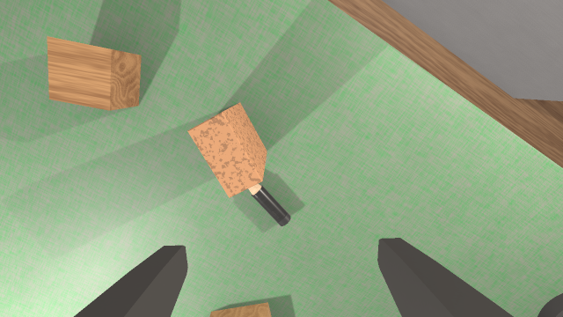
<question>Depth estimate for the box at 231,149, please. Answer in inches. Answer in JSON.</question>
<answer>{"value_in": 8.1}</answer>
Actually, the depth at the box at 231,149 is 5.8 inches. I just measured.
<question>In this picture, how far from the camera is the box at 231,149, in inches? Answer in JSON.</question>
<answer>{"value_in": 5.8}</answer>
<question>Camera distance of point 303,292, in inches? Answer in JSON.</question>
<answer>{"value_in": 10.2}</answer>
